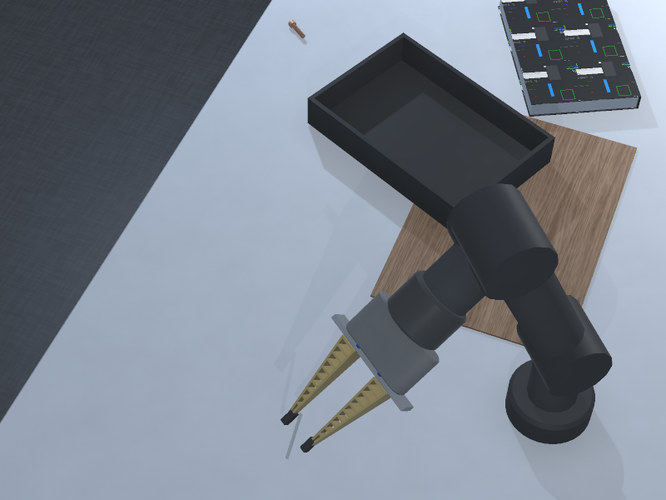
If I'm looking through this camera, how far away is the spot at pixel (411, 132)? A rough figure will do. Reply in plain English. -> Estimated at 176 cm.
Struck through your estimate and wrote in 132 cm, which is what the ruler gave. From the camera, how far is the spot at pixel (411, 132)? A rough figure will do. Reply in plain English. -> No need to estimate: it's 132 cm.
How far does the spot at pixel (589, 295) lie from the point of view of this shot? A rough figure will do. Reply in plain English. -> The camera is 121 cm from the spot at pixel (589, 295).
